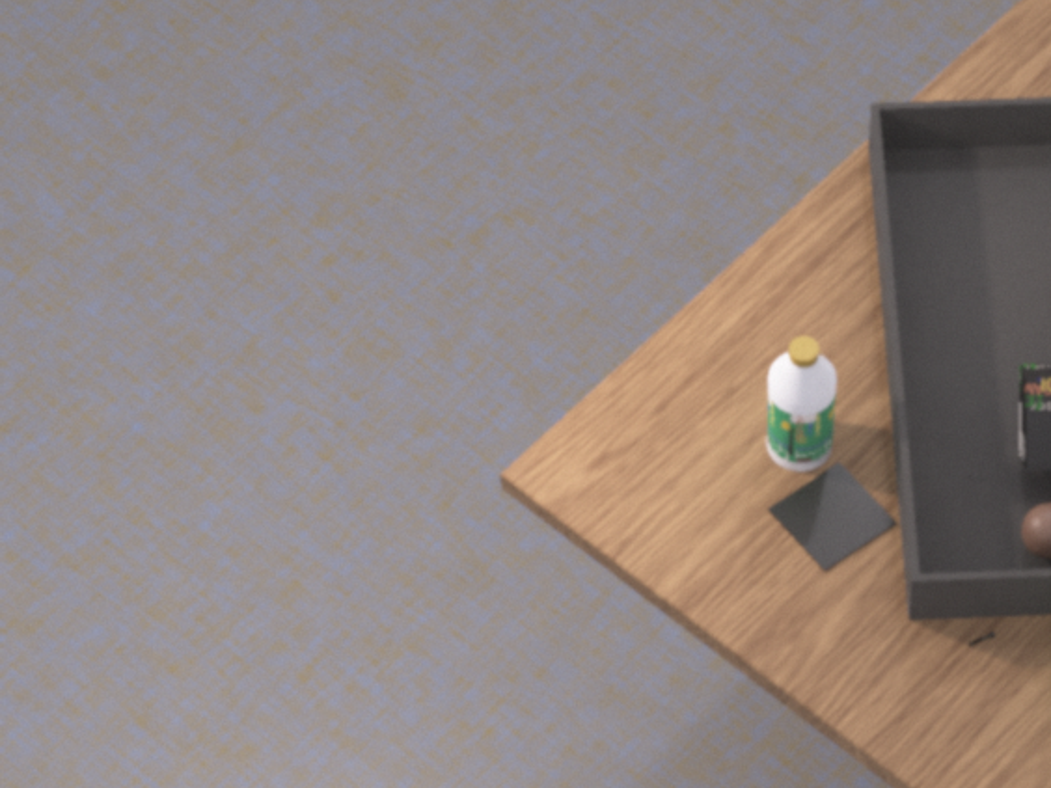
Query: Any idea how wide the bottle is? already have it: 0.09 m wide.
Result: 0.09 m
